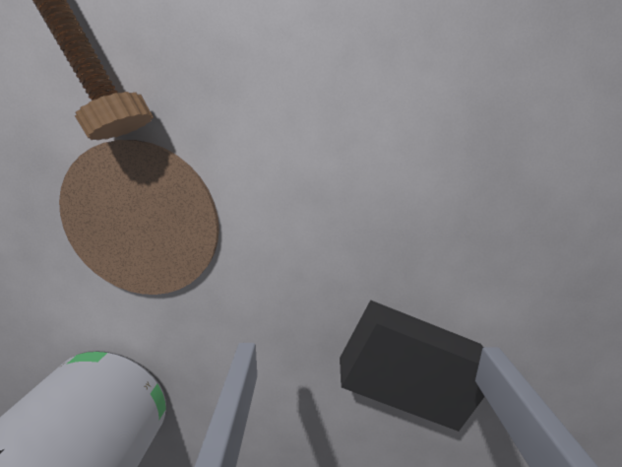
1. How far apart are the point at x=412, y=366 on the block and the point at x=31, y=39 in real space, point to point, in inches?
roughly 9.6in
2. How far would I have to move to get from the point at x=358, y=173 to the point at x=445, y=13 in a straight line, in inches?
roughly 3in
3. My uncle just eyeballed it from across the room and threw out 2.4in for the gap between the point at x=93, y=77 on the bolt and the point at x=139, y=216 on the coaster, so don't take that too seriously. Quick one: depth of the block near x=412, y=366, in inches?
roughly 6.4in
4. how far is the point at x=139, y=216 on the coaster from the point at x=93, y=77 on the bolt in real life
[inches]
roughly 2.6in
